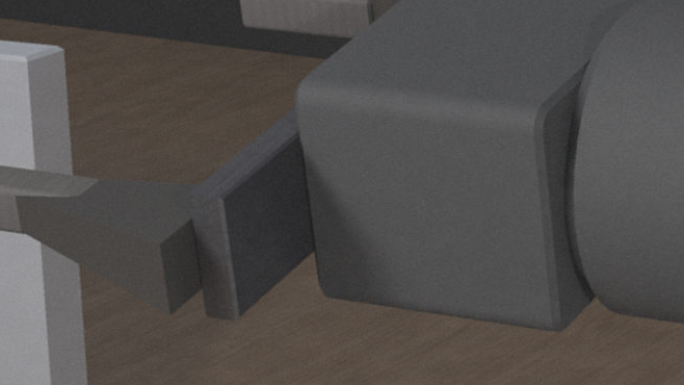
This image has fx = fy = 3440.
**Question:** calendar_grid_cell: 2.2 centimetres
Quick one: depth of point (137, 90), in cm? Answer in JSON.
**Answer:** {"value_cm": 493.2}

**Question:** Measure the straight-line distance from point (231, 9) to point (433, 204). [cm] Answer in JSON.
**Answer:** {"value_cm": 465.9}

